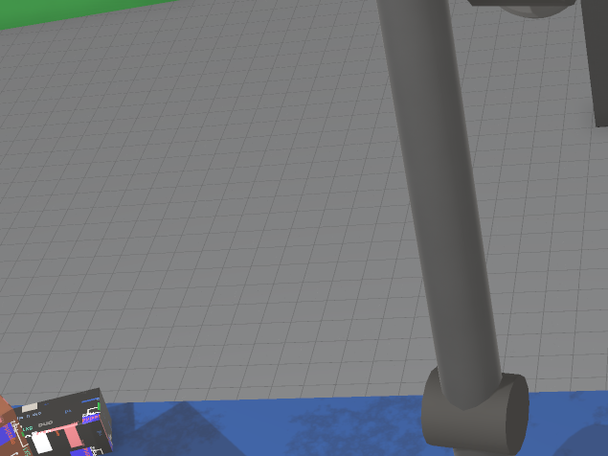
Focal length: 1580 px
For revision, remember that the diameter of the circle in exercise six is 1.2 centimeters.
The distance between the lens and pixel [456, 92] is 101.3 centimeters.
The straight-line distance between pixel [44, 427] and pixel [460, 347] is 44 centimeters.
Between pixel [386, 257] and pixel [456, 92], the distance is 186.3 centimeters.
